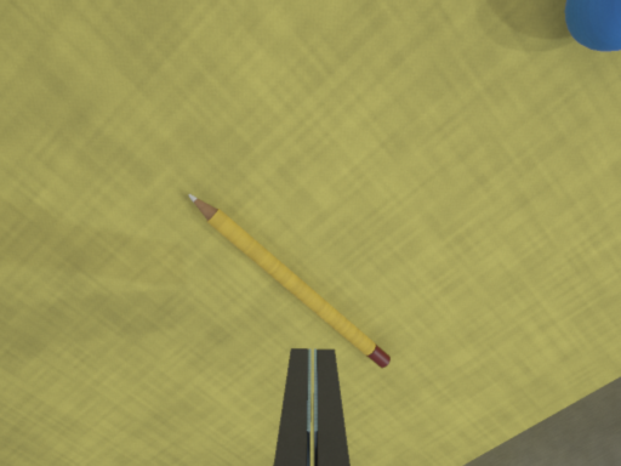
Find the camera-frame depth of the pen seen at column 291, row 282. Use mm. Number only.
200
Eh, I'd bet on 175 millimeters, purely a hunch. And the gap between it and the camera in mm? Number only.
200
